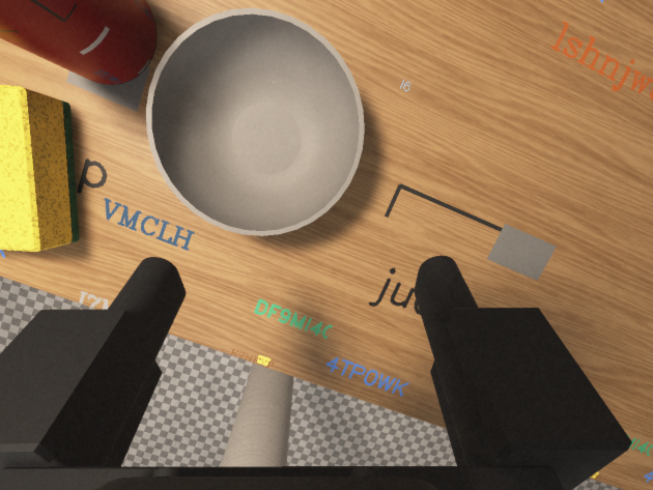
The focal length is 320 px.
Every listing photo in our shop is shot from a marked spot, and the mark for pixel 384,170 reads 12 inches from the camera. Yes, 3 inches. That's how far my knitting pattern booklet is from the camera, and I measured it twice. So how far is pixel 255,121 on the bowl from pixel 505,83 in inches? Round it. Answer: 9 inches.
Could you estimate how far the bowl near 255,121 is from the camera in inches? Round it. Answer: 11 inches.
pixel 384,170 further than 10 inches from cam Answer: Yes.
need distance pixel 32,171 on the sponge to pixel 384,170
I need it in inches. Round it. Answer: 11 inches.
